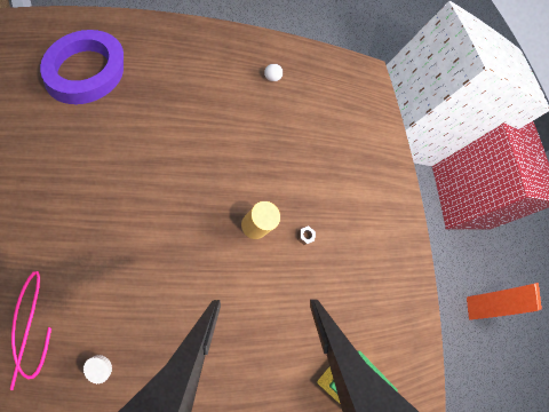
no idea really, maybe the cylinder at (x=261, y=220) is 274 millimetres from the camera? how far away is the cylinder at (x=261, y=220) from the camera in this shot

355 millimetres or so.

